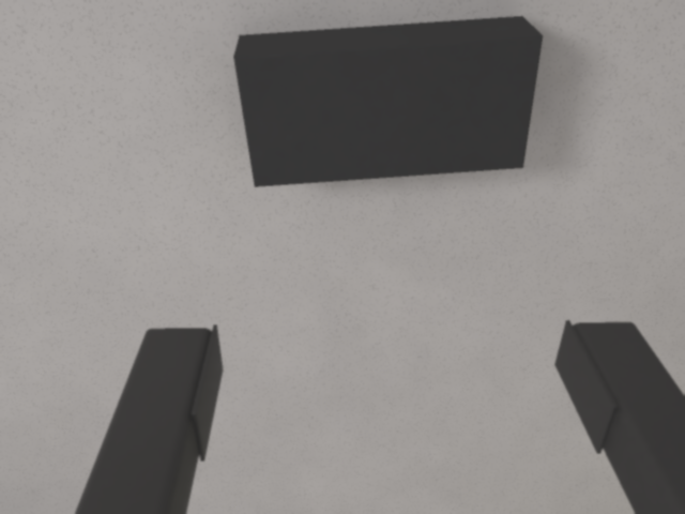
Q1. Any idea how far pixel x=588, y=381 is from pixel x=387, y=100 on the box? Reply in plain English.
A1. In the real scene, pixel x=387, y=100 on the box and pixel x=588, y=381 are separated by 13.6 cm, point to point.

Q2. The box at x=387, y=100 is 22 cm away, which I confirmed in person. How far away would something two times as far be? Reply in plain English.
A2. Going by the figure you gave, it's 44 cm.

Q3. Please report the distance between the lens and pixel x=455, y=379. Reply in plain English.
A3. The range from the camera to pixel x=455, y=379 is 35.5 cm.

